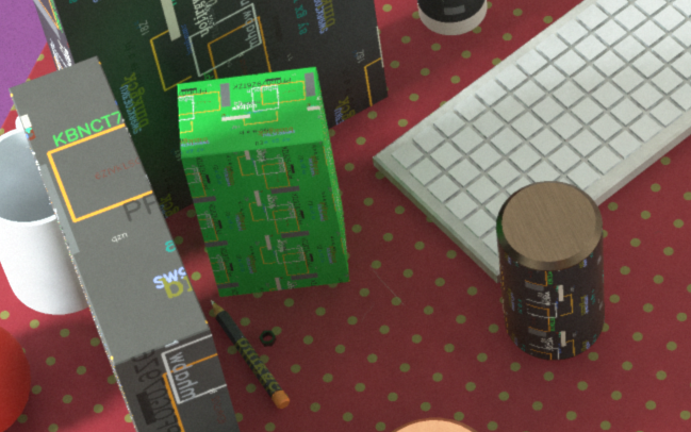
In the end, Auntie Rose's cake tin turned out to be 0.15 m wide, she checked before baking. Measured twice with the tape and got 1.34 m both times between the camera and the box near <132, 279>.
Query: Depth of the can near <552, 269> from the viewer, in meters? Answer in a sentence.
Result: That's 1.52 m.
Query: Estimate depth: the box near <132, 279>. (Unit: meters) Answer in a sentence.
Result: I'll go with the given 1.34 m.
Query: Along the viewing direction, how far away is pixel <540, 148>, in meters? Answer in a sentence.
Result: That's 1.69 m.
